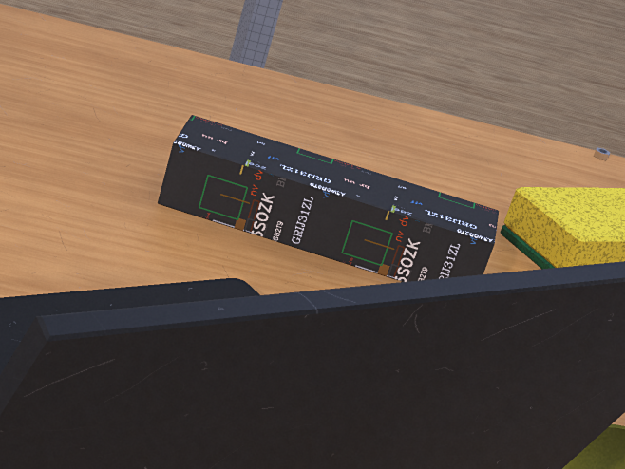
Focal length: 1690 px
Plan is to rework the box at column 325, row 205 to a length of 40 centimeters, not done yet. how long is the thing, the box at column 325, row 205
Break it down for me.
Distance from the camera ≈ 92.4 cm
Opposite edges: (169, 158), (488, 257)
Apparent size = √((488 - 169)² + (257 - 158)²) = 334 px
Physical size = distance from the camera · apparent size / focal length = 92.4 · 334 / 1690 = 18.3 cm
